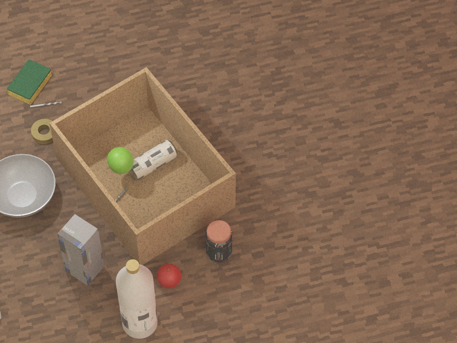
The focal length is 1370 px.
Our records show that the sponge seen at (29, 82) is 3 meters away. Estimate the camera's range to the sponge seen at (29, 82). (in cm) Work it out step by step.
Depth = 300.0 cm (your figure)
No estimate is needed, so the answer is 300.0 cm.
